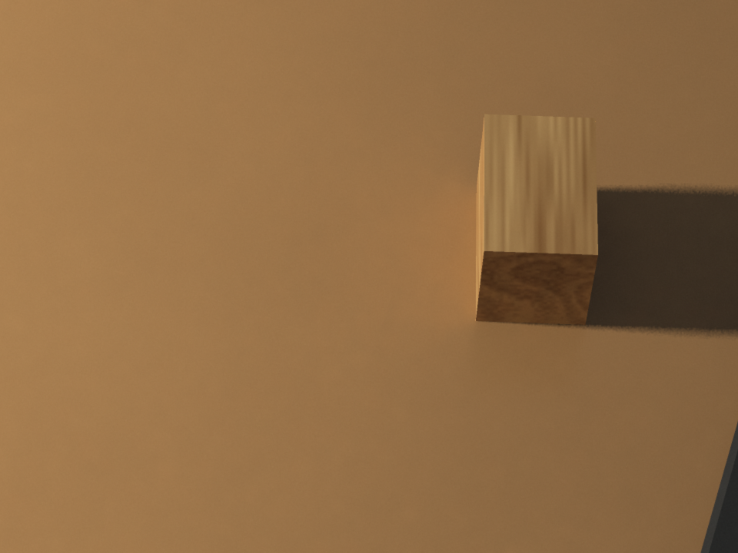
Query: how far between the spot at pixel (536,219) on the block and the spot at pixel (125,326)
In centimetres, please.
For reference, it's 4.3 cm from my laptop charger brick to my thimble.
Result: 11.6 cm
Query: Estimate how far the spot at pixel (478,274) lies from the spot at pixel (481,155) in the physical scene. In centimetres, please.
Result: 3.3 cm
